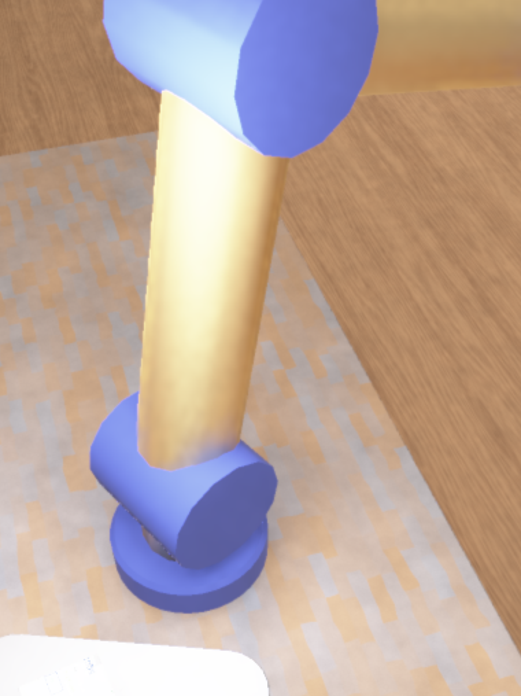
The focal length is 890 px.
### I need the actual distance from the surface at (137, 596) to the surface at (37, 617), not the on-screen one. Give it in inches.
Approx. 3.1 inches

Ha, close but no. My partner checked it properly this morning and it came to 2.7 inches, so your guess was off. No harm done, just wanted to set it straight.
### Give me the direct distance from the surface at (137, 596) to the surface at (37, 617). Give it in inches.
2.7 inches

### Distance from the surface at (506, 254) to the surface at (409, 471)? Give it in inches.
Approx. 60.3 inches

